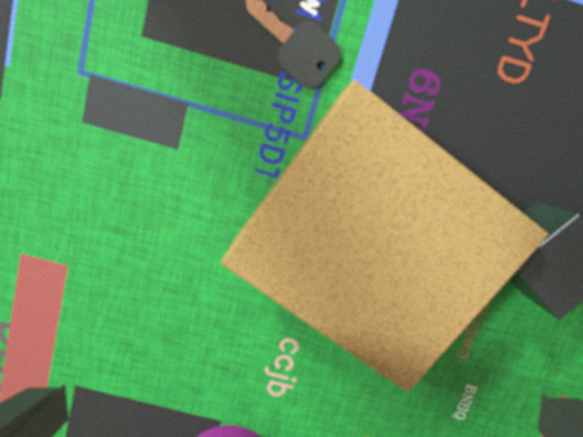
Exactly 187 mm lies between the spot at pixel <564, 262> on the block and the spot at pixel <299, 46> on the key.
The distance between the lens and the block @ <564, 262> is 230 mm.
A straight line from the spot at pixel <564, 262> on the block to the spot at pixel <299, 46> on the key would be 187 mm long.
